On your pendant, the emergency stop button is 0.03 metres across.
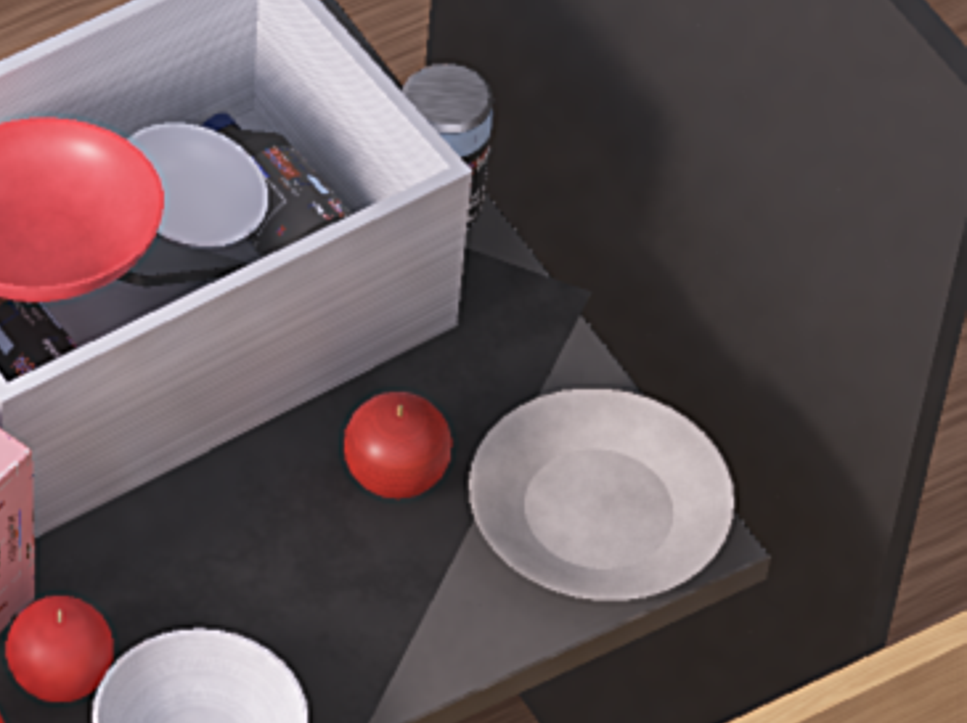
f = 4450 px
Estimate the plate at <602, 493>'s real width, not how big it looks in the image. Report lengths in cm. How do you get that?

Depth: about 308.8 cm
Edge pixels: (470, 495), (732, 495)
Span in pixels = 732 - 470 = 262 px
True span = depth * span in pixels / focal length = 308.8 * 262 / 4450 = 18.2 cm
